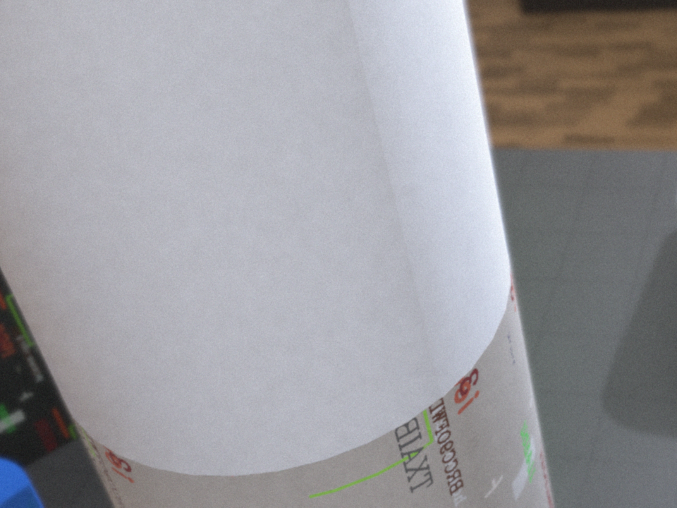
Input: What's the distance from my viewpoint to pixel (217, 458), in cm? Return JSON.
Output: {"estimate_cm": 22.1}
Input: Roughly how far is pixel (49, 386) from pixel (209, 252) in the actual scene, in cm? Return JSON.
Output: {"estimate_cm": 27.6}
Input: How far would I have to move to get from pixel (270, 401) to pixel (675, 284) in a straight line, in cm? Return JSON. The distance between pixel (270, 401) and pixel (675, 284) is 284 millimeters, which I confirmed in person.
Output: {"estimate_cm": 28.4}
